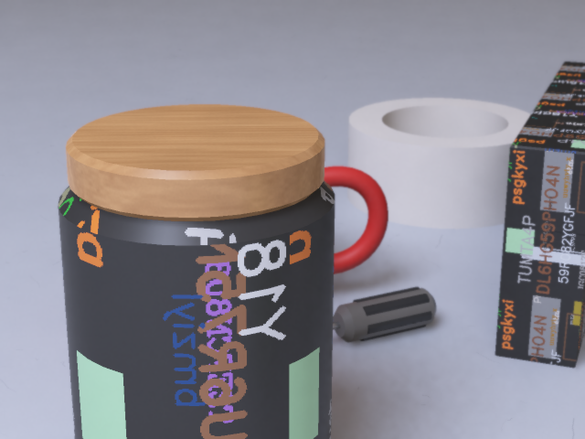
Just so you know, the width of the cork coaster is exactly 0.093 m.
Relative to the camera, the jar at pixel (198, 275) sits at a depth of 0.316 m.
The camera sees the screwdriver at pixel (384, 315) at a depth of 0.501 m.
